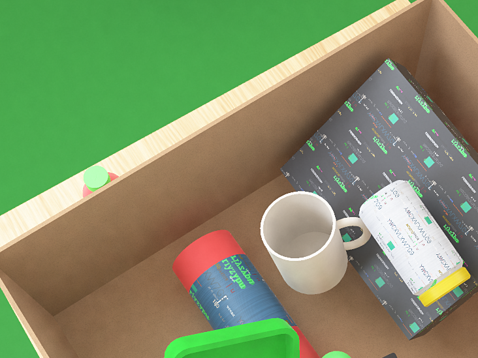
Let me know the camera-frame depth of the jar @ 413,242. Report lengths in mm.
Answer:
844 mm.
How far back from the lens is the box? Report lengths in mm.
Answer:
919 mm.
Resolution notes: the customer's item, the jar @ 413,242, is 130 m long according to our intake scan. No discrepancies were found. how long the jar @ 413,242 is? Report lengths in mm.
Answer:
130 m can't be right. It looks like about 133 mm.
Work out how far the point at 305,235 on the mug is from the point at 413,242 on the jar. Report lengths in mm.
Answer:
189 mm.
